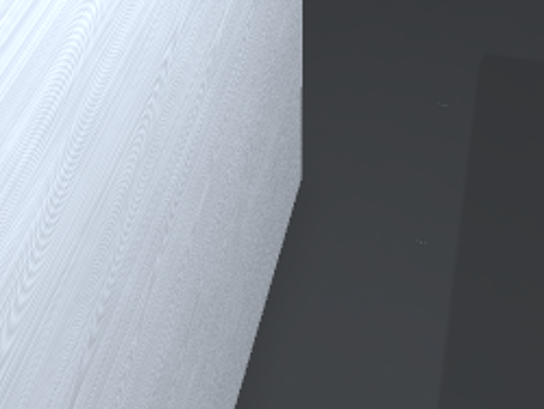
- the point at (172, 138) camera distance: 0.415 m
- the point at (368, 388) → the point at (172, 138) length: 0.594 m
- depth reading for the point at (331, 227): 1.03 m
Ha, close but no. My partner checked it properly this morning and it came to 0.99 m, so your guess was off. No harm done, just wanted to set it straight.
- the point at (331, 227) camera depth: 0.99 m
